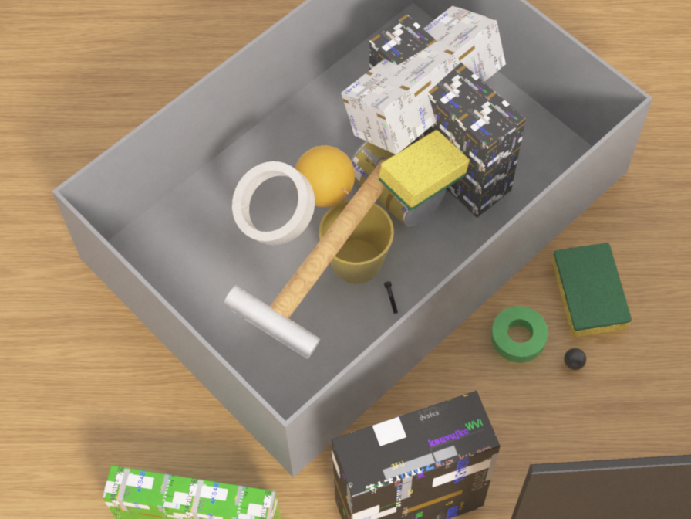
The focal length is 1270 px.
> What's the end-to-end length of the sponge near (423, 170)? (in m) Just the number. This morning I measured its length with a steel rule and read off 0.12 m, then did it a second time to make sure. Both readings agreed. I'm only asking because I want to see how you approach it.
0.12
